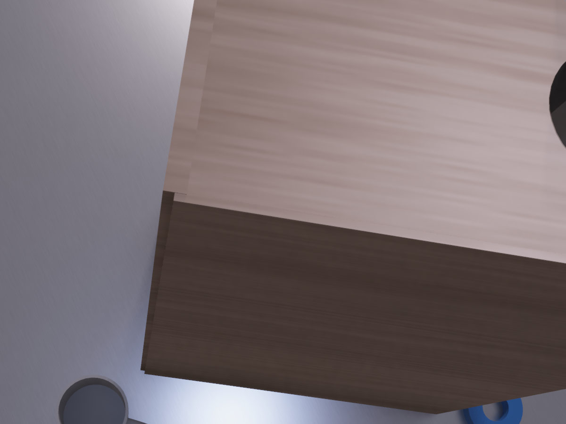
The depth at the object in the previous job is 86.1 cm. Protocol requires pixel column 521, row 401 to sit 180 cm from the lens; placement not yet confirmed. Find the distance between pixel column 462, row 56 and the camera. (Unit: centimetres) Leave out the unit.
44.1

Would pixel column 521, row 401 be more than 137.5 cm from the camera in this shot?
No.

